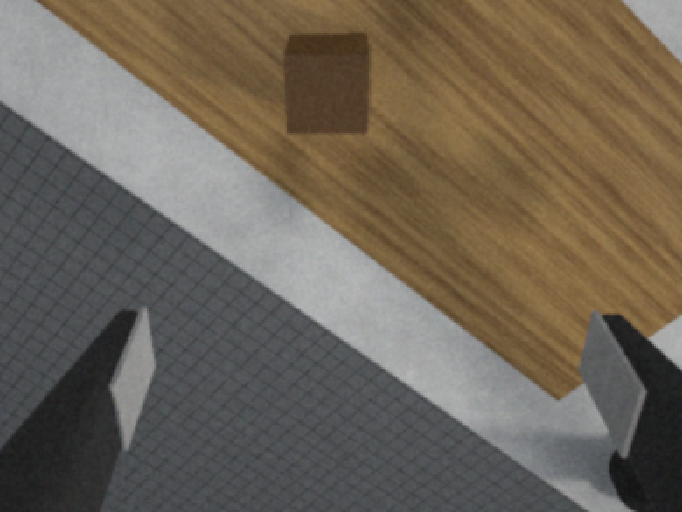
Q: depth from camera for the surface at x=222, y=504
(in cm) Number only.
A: 175.1
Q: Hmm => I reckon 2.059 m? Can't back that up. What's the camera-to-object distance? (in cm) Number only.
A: 175.1
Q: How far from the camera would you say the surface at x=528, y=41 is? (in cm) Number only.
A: 39.9
